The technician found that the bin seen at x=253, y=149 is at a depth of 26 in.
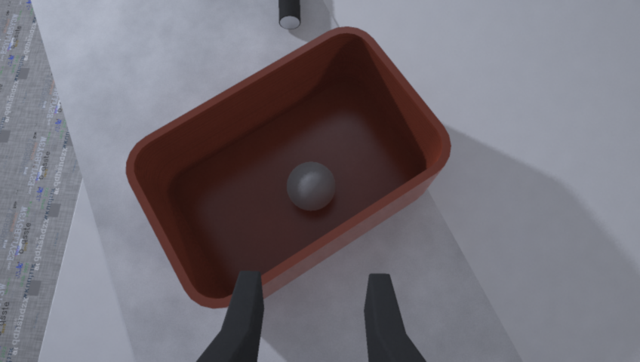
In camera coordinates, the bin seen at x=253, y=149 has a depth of 26 in.
